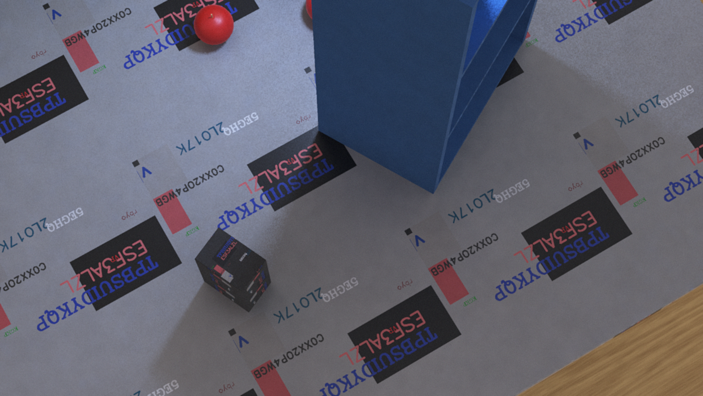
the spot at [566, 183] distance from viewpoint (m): 2.27
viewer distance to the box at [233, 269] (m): 2.07
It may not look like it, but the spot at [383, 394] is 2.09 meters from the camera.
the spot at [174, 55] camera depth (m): 2.25
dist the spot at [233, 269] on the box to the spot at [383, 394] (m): 0.31
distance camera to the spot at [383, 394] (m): 2.09
